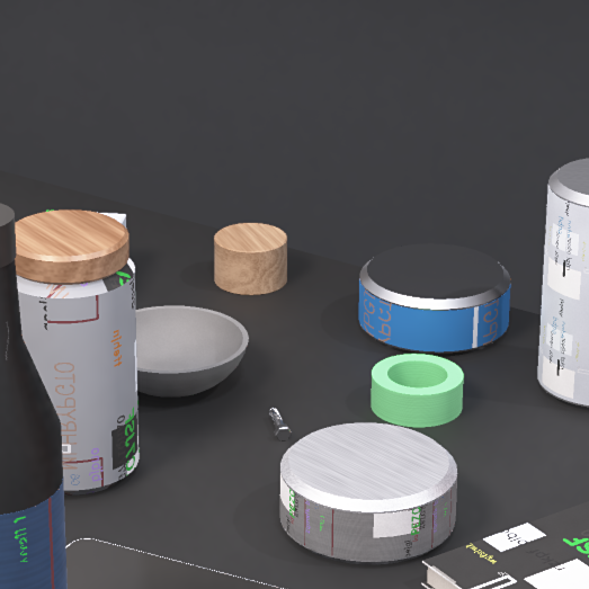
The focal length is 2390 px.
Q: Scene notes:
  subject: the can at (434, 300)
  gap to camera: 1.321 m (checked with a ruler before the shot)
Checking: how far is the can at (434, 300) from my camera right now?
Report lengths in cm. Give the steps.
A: Depth = 132.1 cm (given)
There's nothing to calculate: the depth is 132.1 cm.
